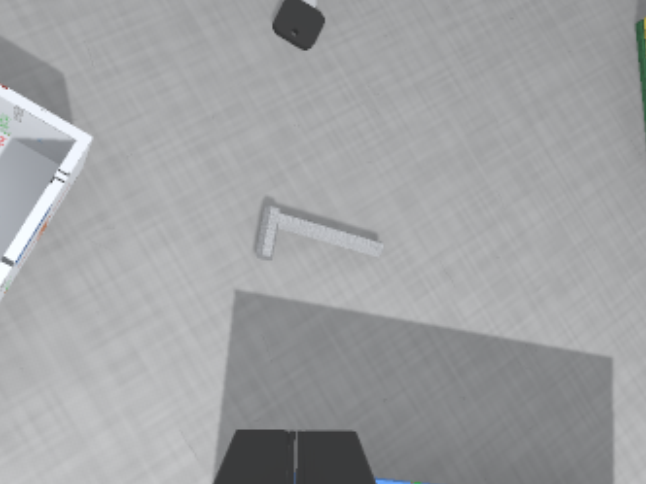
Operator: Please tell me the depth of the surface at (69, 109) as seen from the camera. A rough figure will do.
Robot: 0.37m.
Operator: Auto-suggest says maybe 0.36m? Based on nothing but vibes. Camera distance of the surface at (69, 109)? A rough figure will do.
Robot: 0.37m.
